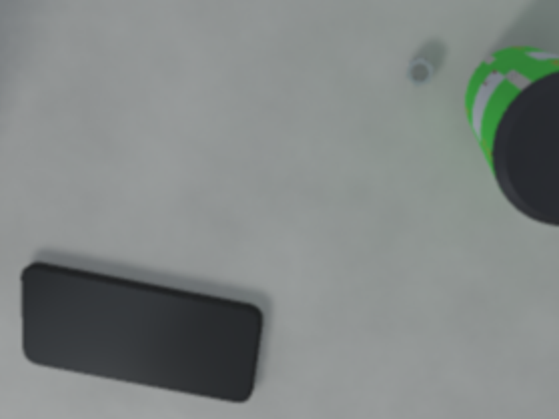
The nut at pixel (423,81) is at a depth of 320 mm.
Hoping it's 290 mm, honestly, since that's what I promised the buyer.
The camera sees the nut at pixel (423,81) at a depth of 320 mm.
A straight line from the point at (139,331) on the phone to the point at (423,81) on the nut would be 224 mm long.
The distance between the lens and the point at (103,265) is 398 mm.
